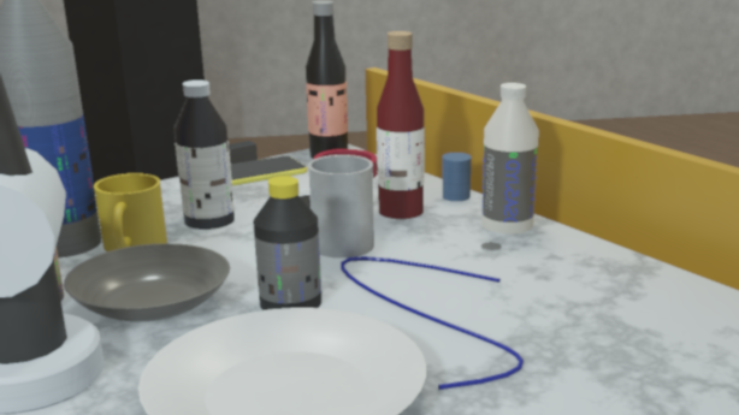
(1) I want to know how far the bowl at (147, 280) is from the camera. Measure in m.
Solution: Estimated at 1.021 meters.
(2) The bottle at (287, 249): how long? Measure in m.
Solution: Roughly 0.132 meters at its longest.
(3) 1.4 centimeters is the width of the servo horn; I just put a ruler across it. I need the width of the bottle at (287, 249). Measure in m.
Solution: Roughly 0.062 meters.
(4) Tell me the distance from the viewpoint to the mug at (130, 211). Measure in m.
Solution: It's 1.076 meters away.
